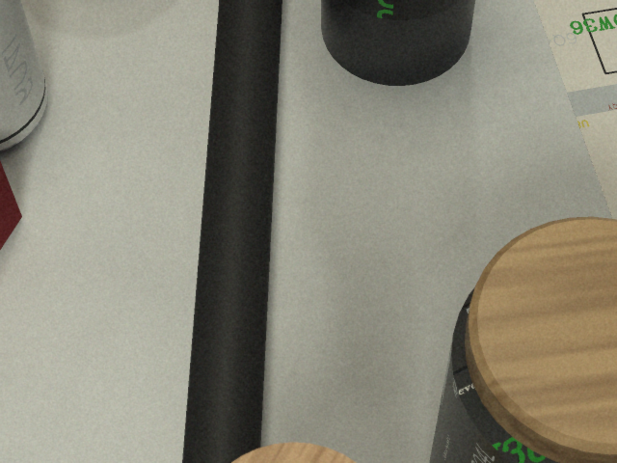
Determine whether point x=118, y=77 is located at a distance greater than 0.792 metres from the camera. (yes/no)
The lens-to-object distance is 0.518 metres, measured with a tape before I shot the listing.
no

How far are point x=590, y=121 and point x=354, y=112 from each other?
Straight line: 0.09 metres.

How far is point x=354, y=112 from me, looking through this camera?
0.508 metres from the camera.

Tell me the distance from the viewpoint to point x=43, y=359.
It's 0.457 metres away.

